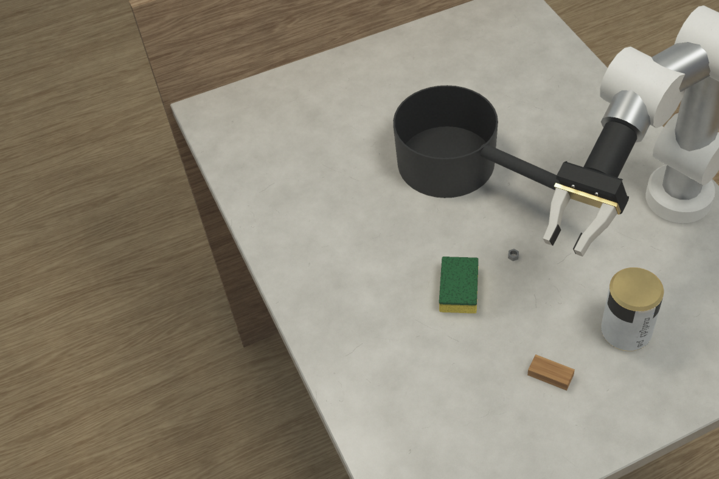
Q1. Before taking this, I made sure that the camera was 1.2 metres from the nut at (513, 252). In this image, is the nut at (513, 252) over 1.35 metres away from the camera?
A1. No.

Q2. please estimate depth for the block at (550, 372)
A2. The camera is 1.08 metres from the block at (550, 372).

